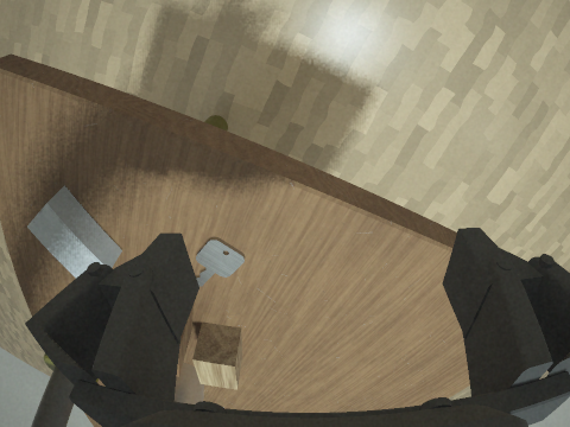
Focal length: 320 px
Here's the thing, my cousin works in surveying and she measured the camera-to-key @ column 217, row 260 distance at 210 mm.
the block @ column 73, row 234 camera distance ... 181 mm.
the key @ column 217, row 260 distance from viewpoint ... 210 mm.
